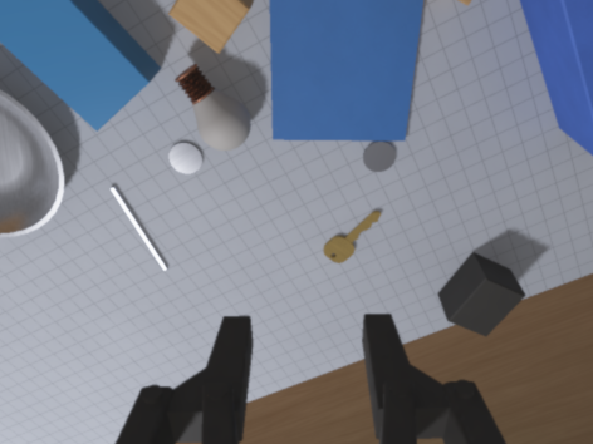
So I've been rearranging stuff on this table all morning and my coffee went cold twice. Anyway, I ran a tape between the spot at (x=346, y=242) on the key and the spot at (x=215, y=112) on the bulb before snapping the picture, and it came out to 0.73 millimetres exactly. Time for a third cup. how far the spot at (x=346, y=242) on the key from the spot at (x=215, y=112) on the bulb Roughly 139 millimetres. The 0.73 millimetres figure must have the wrong number or unit.
